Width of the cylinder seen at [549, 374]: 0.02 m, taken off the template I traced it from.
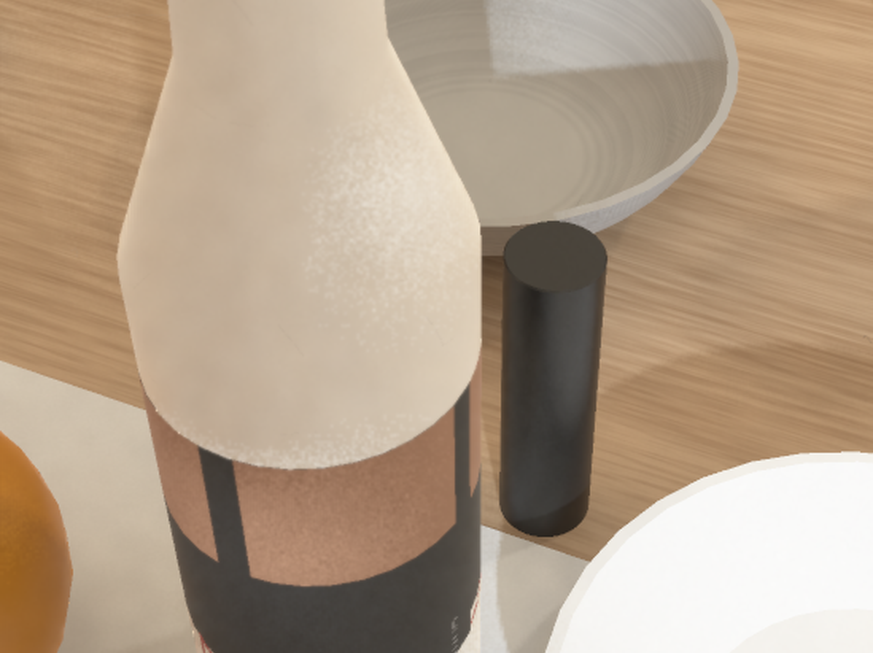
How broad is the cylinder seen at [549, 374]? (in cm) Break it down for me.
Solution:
Actual size ≈ 2.0 cm (your figure)
There's nothing to calculate: the width is 2.0 cm.
